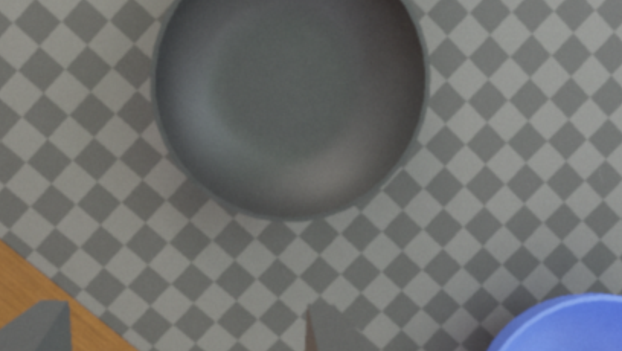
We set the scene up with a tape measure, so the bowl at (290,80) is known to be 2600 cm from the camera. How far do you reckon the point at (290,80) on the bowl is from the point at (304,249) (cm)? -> I'd say 11 cm.
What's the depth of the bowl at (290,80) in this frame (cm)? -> I think there's been a mix-up: it looks like 36 cm, not 2600 cm.
